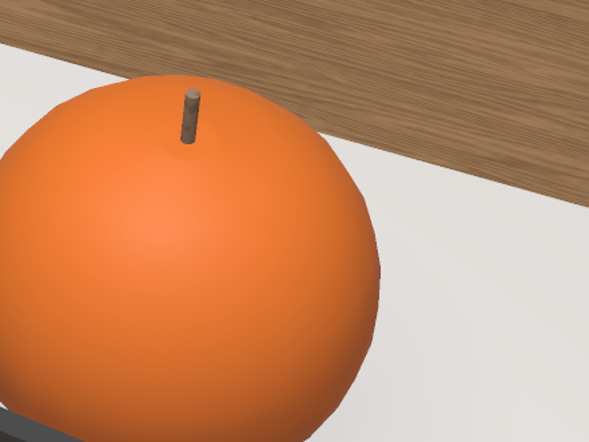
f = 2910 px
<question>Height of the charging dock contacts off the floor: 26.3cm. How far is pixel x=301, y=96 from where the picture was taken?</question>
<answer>159.3cm.</answer>
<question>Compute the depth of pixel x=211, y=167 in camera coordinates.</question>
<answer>47.8cm.</answer>
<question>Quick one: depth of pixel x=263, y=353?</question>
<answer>47.4cm.</answer>
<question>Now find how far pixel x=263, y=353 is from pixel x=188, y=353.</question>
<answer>1.3cm.</answer>
